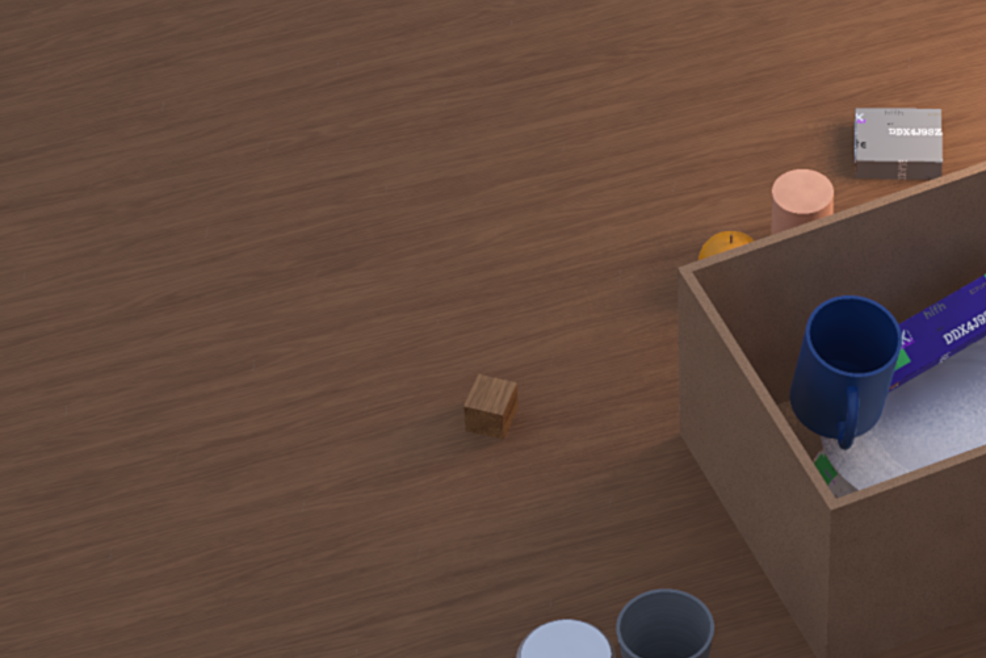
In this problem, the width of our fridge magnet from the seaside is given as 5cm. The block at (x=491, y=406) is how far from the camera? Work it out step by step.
Real size ≈ 4.5 cm
Endpoints: (466, 401), (515, 412)
Size in pixels = √((515 - 466)² + (412 - 401)²) = 50 px
Focal length ≈ 4310 px
Distance from the camera = focal length · real size / size in pixels = 4310 · 4.5 / 50 = 387.9 cm
